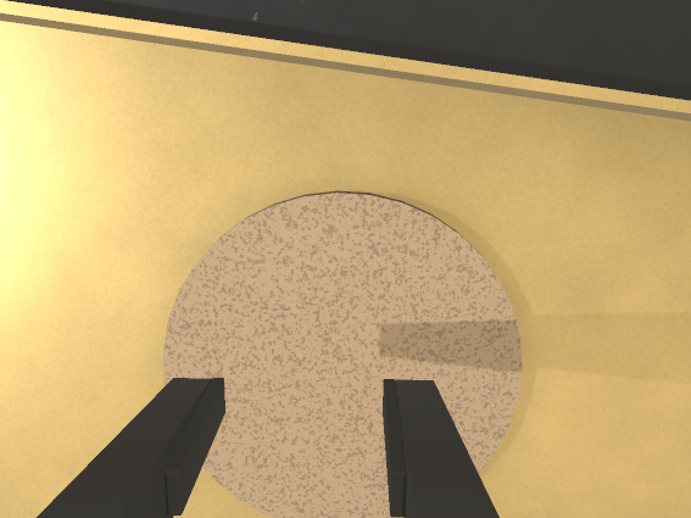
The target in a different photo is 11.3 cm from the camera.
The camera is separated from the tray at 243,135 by 15.1 cm.
